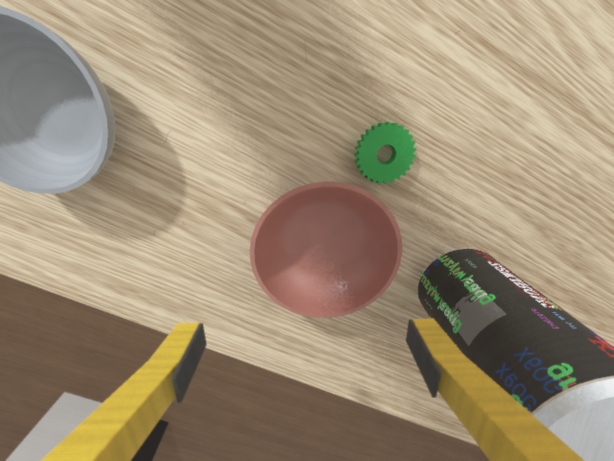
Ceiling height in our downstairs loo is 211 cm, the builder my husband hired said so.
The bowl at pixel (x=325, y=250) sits 21 cm from the camera.
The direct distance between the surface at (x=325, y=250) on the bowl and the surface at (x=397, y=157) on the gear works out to 8 cm.
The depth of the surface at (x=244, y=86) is 17 cm.
